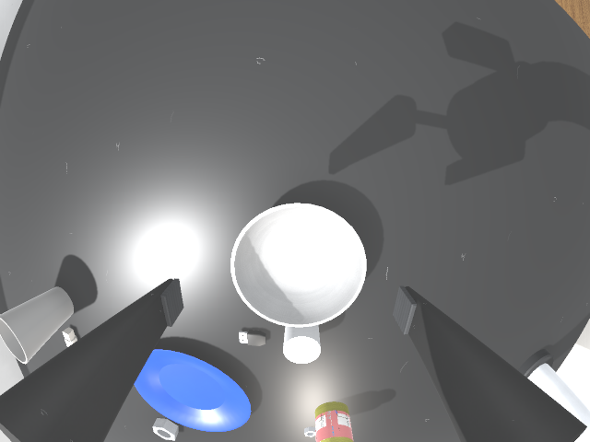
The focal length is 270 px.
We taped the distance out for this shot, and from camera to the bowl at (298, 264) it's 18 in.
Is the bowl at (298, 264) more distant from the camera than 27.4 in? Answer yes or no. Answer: no
